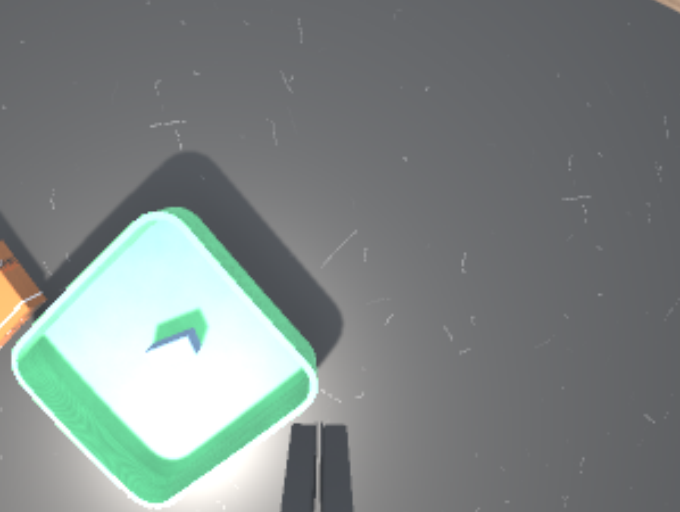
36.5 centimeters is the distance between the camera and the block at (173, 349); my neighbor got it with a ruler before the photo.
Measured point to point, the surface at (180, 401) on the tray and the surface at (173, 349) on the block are 6.2 centimeters apart.
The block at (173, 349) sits 36.5 centimeters from the camera.
